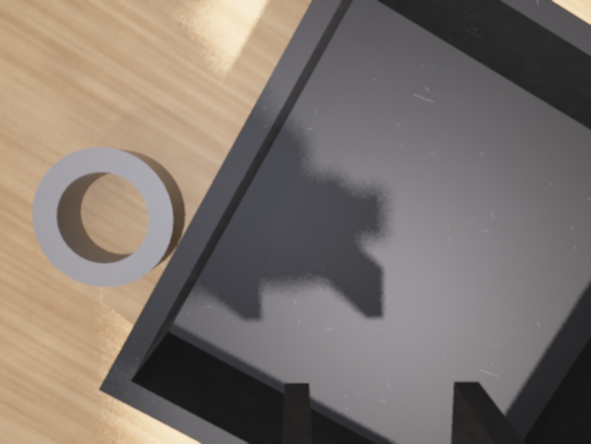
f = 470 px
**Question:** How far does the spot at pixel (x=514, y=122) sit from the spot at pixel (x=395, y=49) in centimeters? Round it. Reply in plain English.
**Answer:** A straight line from the spot at pixel (x=395, y=49) to the spot at pixel (x=514, y=122) would be 5 cm long.

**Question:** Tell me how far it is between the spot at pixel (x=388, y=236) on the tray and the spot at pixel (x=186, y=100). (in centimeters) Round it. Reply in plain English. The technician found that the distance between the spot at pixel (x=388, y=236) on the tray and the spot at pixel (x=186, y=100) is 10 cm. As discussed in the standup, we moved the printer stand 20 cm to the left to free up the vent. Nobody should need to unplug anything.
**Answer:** The spot at pixel (x=388, y=236) on the tray and the spot at pixel (x=186, y=100) are 10 cm apart.

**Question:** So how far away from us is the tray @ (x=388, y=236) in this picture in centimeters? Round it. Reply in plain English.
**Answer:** The distance from the camera to the tray @ (x=388, y=236) is 19 cm.

